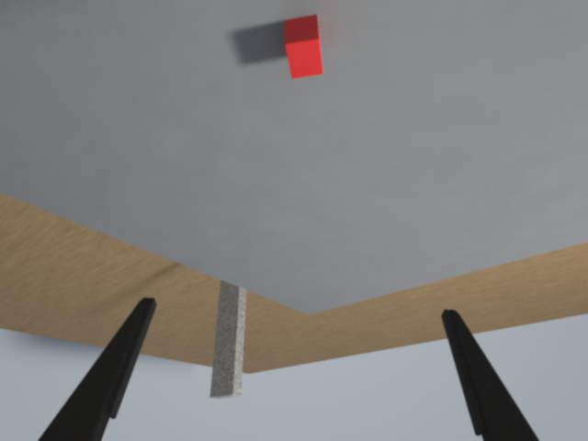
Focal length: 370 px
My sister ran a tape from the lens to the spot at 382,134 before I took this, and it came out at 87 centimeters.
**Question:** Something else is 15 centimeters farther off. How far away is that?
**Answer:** 102 centimeters

